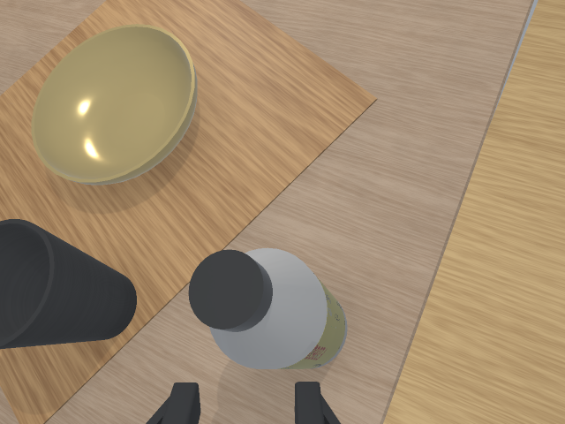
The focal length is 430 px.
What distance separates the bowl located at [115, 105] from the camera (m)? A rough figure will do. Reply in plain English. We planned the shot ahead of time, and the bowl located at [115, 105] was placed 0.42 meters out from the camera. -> The distance between the lens and the bowl located at [115, 105] is 0.42 meters.
